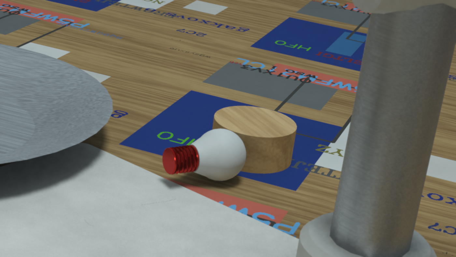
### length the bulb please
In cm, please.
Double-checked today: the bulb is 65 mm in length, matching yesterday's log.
6.5 centimetres.

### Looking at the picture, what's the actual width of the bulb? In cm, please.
~3.5 centimetres.

